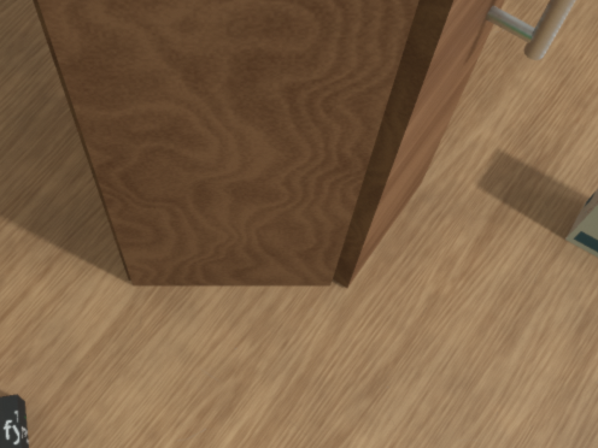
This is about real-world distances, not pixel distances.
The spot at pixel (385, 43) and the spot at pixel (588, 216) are 33.7 cm apart.
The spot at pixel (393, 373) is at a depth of 65.2 cm.
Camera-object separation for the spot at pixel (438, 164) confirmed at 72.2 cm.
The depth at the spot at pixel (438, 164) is 72.2 cm.
